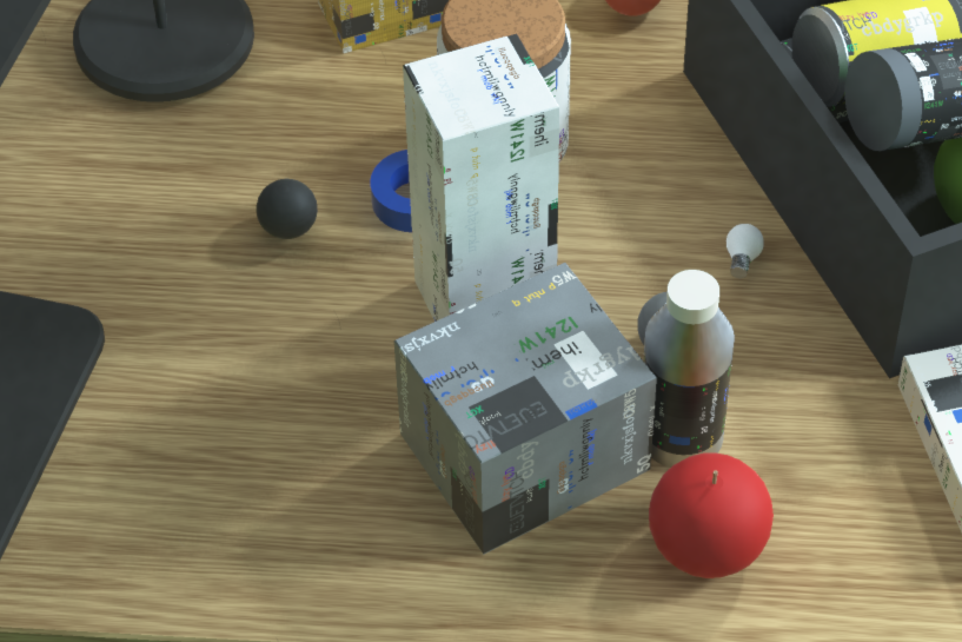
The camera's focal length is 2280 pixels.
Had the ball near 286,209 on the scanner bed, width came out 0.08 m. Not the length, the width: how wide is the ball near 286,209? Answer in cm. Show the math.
Real size: about 8.0 cm, as given
There's nothing to calculate: the width is 8.0 cm.
